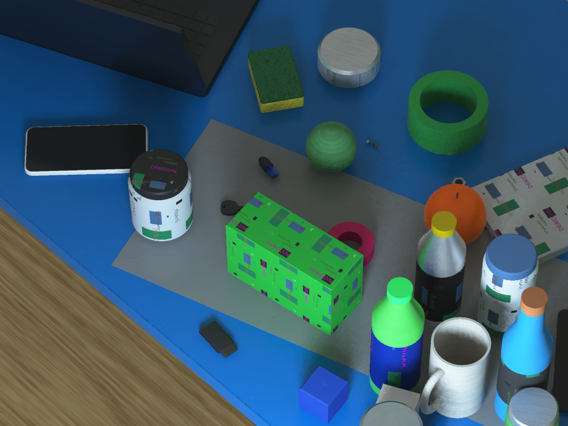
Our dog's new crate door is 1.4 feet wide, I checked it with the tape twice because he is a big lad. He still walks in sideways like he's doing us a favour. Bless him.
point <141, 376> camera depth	12.8 feet
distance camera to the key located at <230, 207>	9.7 feet
